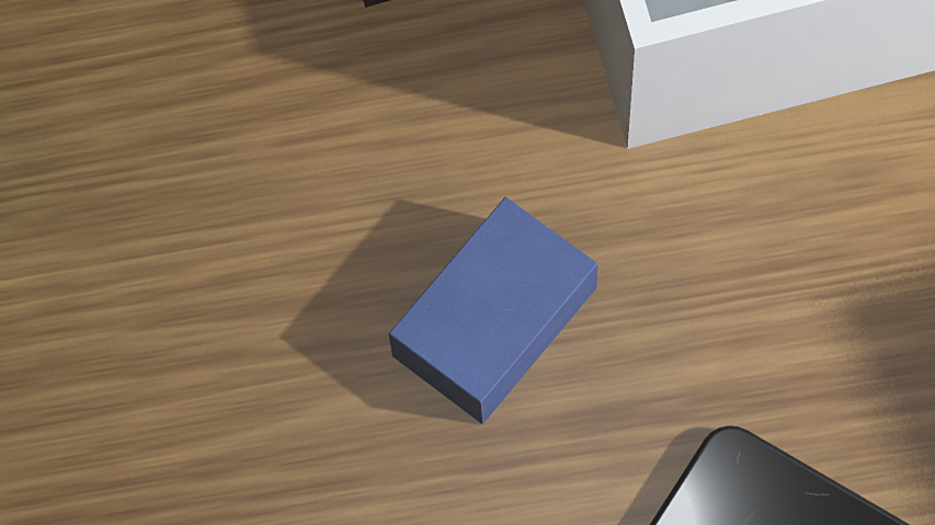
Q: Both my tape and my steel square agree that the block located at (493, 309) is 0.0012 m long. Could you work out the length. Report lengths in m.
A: That 0.0012 m doesn't fit this picture. I'd estimate 0.061 m.
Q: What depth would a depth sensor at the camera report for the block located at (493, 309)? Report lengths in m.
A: Somewhere near 0.825 m.
